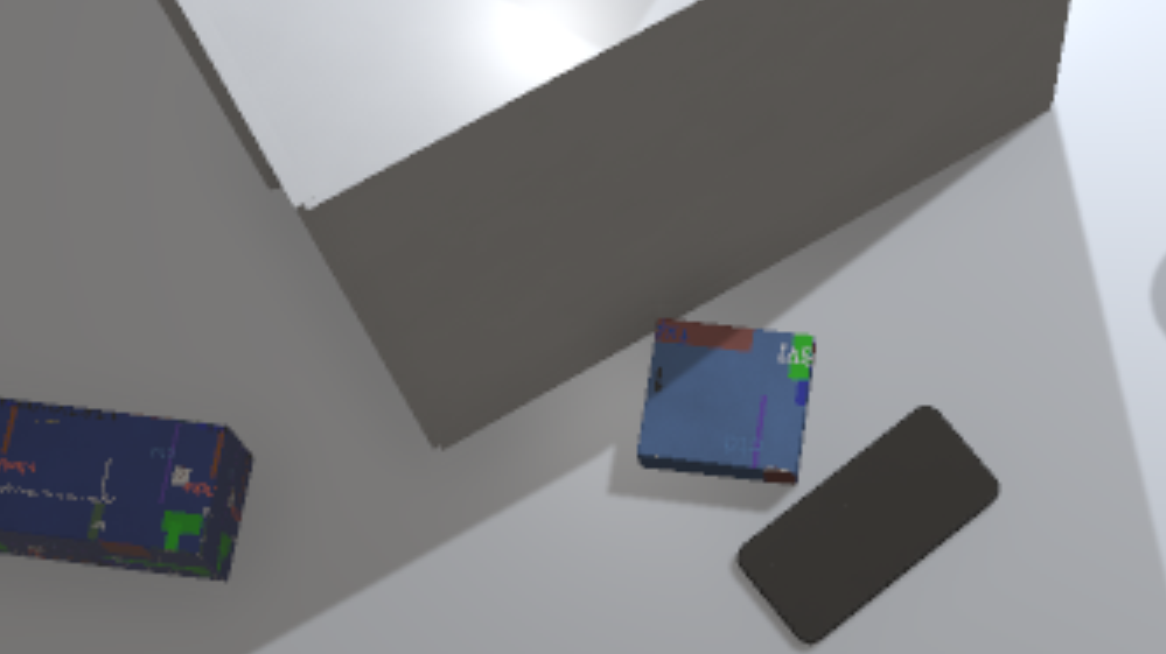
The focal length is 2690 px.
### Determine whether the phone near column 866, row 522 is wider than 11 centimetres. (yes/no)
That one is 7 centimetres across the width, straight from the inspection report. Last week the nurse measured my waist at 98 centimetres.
No

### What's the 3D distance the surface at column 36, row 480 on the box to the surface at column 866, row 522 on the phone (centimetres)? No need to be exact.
47 centimetres

